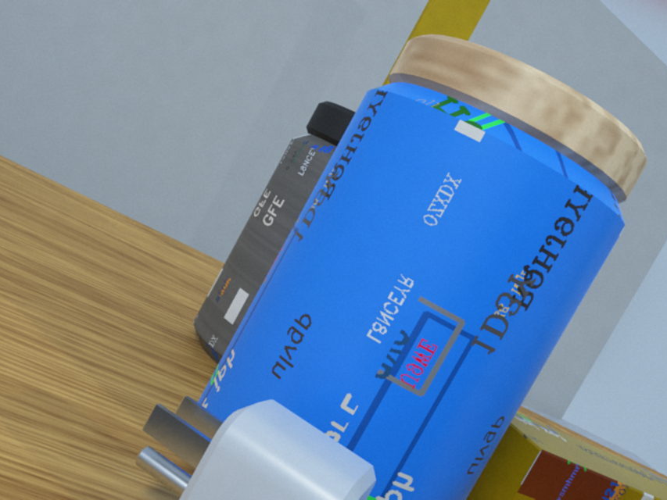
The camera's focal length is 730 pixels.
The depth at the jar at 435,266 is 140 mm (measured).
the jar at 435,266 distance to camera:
140 mm.
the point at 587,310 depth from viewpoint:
4200 mm.
